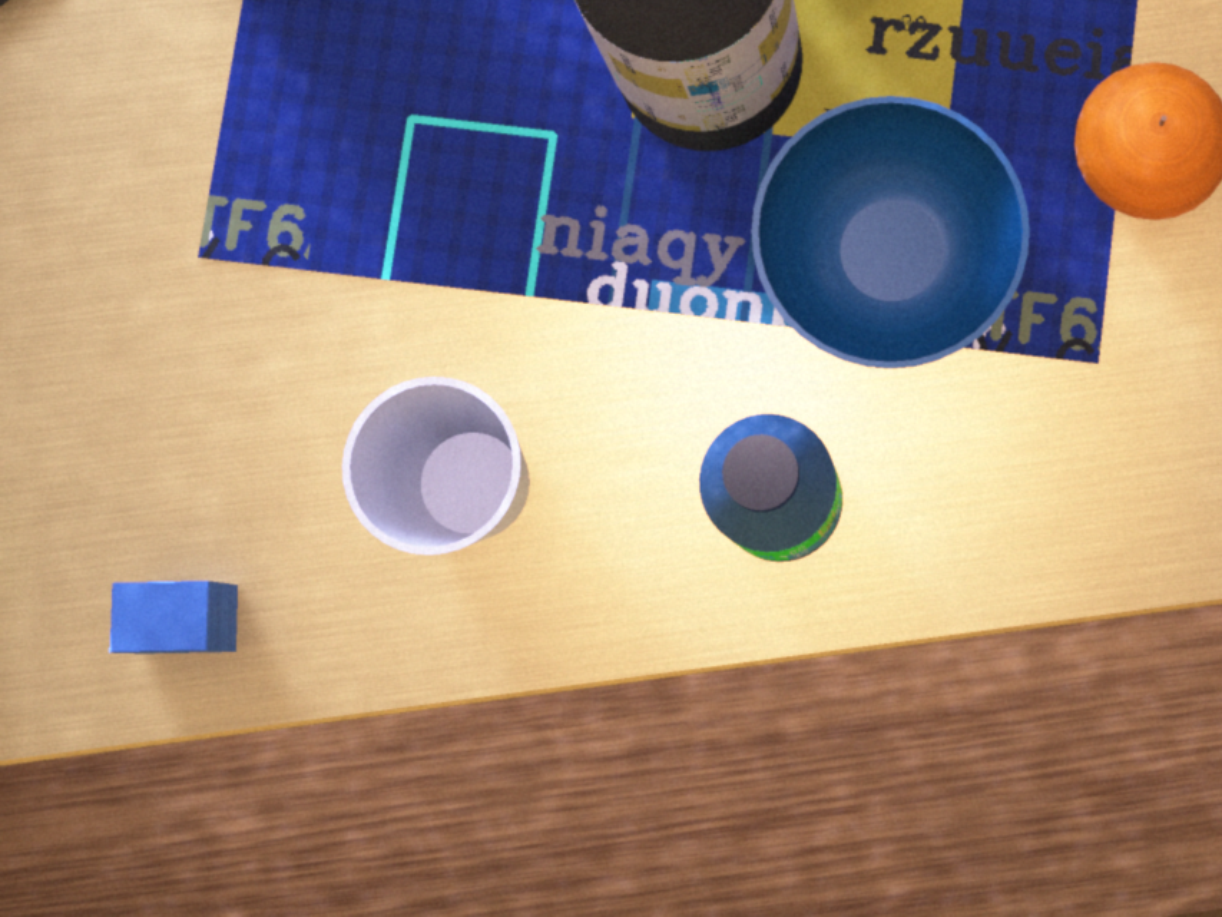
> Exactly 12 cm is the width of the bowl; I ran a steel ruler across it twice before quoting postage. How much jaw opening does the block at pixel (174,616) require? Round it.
3 cm
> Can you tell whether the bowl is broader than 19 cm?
no
